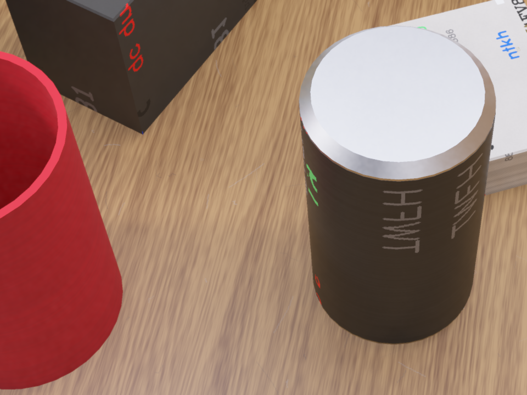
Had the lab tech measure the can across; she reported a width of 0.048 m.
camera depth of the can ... 0.292 m.
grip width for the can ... 0.048 m.
